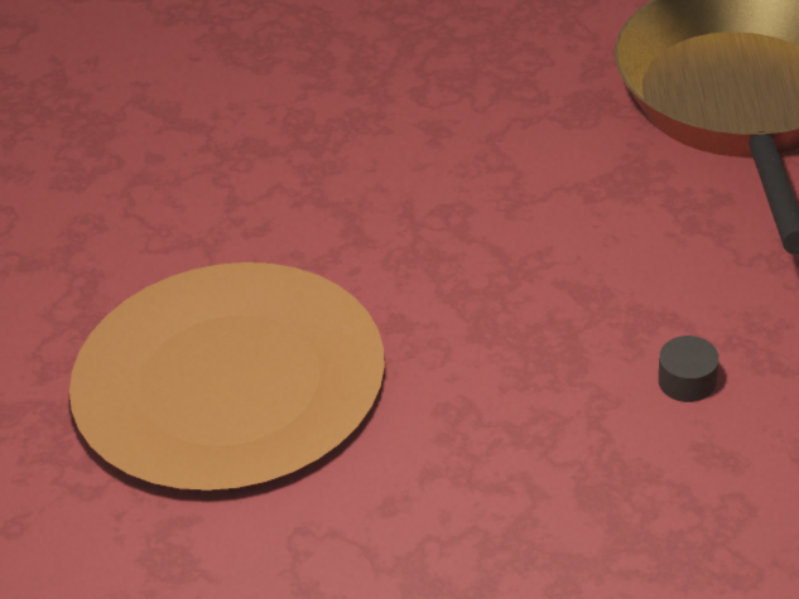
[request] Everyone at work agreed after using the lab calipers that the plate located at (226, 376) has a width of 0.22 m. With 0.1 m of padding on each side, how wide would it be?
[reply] 0.42 m.
